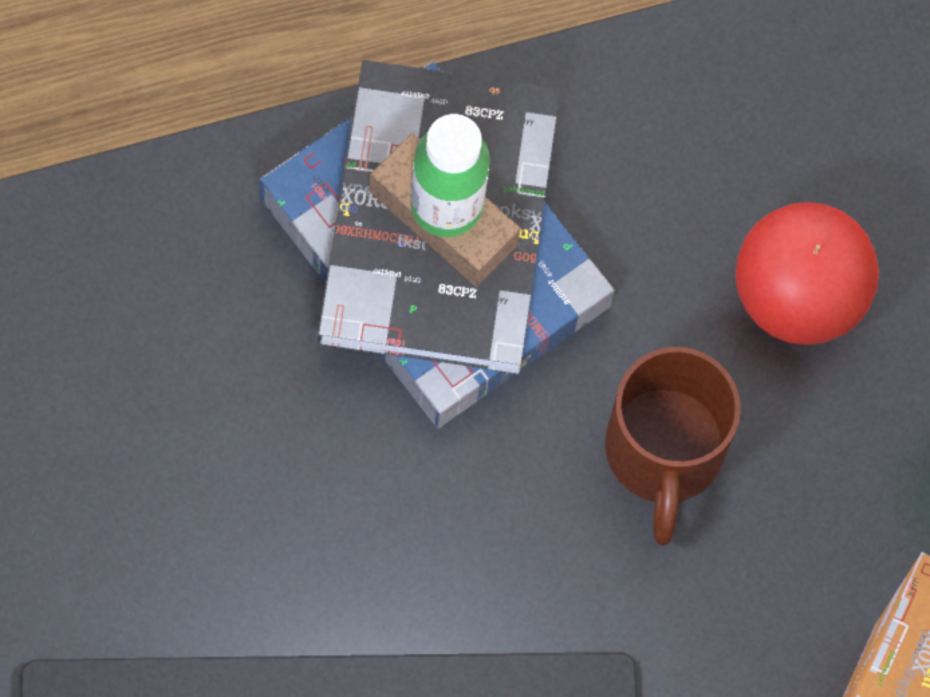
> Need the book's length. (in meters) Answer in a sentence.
The longest visible dimension of the book is 0.18 meters.
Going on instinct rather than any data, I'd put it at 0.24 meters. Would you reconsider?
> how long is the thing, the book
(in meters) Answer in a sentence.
The longest visible dimension of the book is 0.18 meters.
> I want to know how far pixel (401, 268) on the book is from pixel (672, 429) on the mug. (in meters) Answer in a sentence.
Taking depth into account, pixel (401, 268) on the book and pixel (672, 429) on the mug are 0.19 meters apart.
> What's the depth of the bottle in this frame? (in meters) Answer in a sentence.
The z-distance from the camera to the bottle is 2.13 meters.
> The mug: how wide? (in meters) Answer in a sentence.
The physical width of the mug comes out to 0.07 meters.
